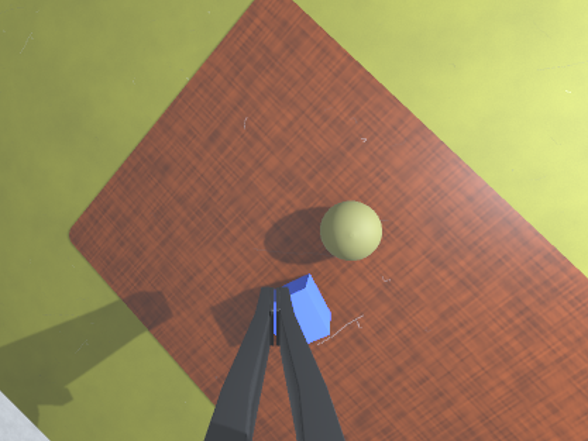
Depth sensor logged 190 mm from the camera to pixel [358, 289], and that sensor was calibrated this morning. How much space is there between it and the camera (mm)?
190 mm
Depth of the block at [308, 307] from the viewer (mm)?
about 165 mm
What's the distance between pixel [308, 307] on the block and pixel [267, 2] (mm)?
about 189 mm
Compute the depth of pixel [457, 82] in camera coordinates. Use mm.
about 171 mm
